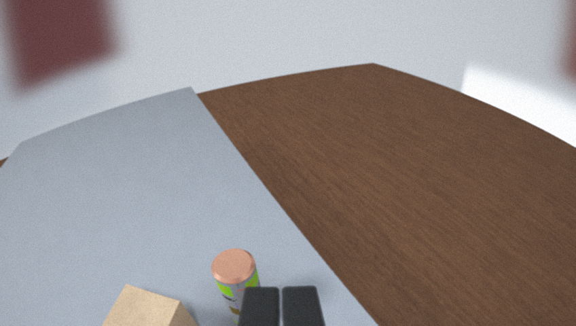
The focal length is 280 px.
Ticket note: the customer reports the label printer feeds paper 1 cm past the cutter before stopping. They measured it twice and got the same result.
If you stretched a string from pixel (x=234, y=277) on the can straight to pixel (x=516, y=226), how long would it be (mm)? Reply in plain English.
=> Straight line: 2133 millimeters.
